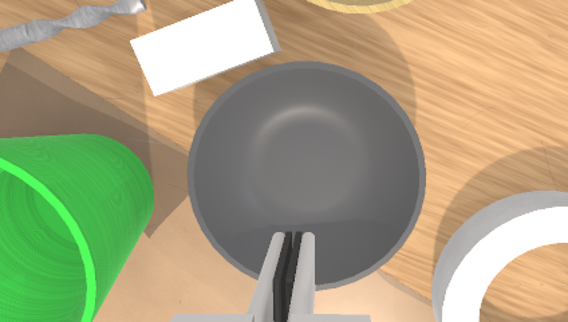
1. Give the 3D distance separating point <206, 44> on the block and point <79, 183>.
Around 0.071 metres, point to point.
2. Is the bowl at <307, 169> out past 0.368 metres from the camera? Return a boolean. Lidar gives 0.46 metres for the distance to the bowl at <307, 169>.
True
